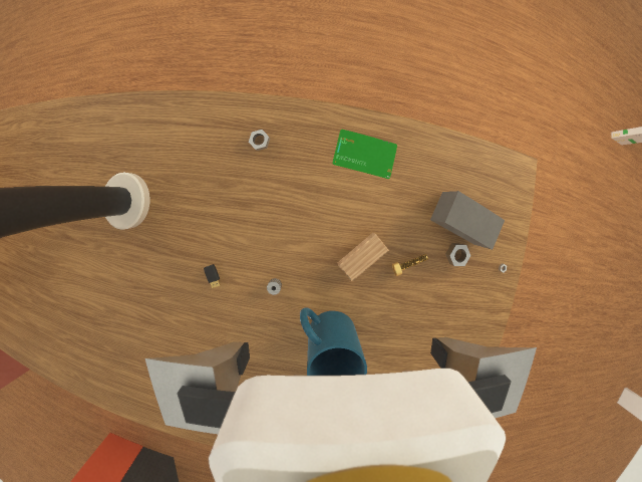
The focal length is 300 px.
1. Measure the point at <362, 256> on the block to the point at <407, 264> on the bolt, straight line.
Close to 7.1cm.
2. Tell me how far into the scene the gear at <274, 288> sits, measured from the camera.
The camera is 42cm from the gear at <274, 288>.
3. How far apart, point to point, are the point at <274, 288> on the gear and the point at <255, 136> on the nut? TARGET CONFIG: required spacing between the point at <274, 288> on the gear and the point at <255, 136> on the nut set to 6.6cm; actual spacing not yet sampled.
About 21.9cm, straight-line.
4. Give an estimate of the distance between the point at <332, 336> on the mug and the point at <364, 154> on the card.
~25.2cm
